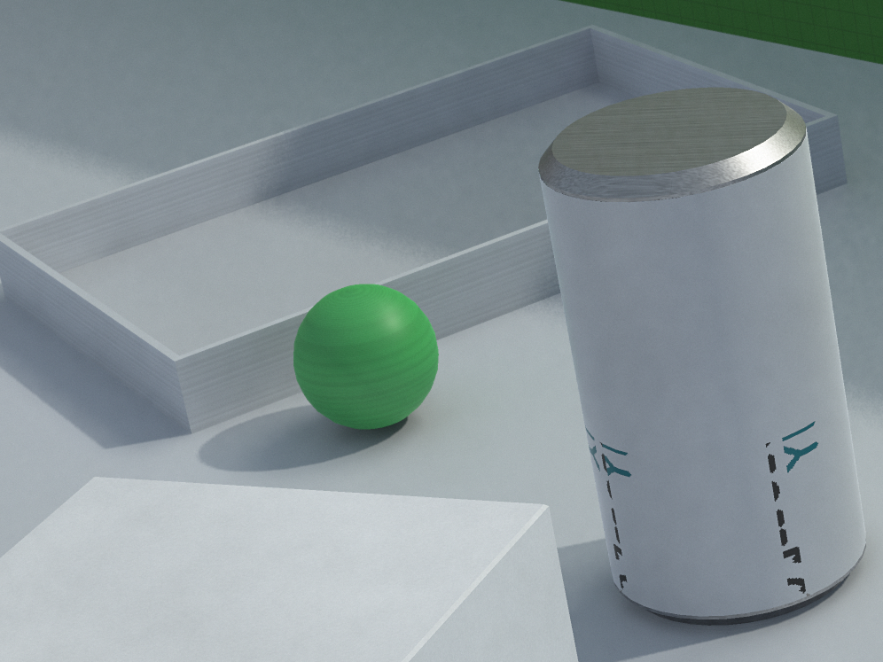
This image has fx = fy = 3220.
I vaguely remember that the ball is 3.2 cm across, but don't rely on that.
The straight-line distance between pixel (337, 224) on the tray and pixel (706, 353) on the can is 35.3 cm.
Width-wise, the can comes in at 6.5 cm.
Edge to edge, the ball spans 4.2 cm.
